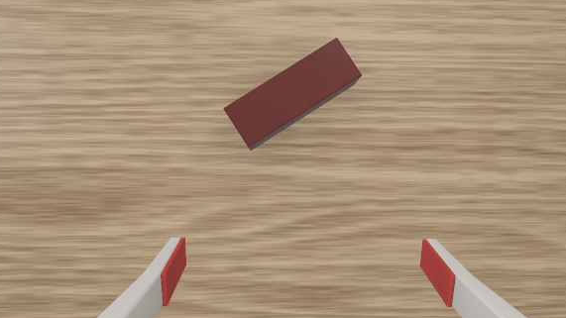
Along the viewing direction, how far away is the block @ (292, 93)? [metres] That's 0.316 m.
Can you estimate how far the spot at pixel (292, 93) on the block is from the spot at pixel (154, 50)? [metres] Straight line: 0.139 m.
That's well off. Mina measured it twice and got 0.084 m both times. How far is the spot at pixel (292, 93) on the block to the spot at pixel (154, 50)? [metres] 0.084 m, going by the figure you gave.
